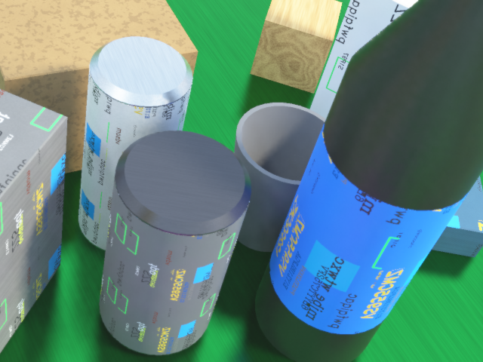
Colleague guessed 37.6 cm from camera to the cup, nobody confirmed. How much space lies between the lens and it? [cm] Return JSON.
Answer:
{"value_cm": 49.7}
